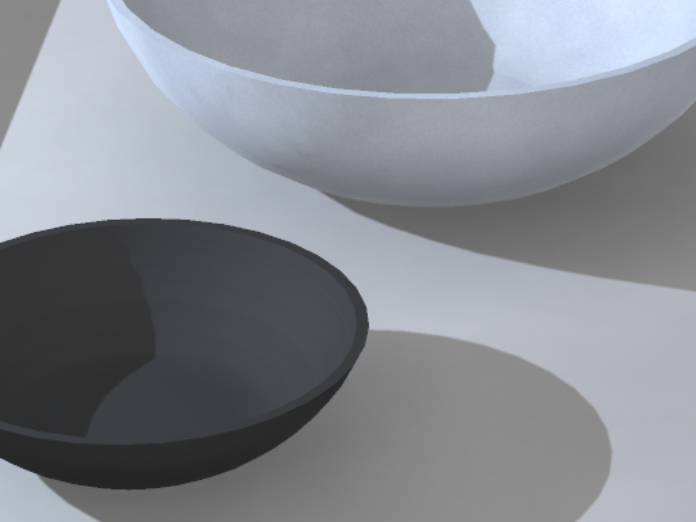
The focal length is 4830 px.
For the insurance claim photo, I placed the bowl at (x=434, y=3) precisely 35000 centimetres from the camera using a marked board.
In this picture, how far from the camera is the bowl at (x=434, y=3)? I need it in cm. It looks closer to 136.1 centimetres, so I'd double-check that 35000 centimetres.
